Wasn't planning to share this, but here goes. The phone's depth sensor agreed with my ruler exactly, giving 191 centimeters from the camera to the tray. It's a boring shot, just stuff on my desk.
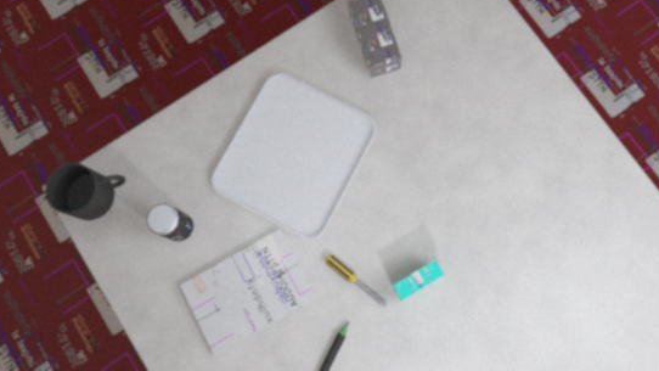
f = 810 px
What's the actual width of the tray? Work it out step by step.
Depth = 191.0 cm (from the question)
Edges: (239, 126), (349, 184)
Apparent size = √((349 − 239)² + (184 − 126)²) = 124 px
Physical size = depth × apparent size ÷ focal length = 191.0 × 124 ÷ 810 = 29.2 cm
